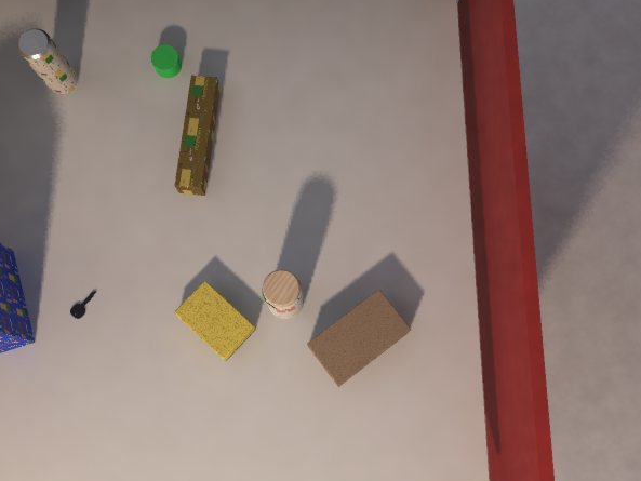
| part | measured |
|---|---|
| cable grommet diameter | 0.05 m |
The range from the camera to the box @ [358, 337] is 1.135 m.
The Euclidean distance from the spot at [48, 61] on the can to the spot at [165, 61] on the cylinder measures 0.192 m.
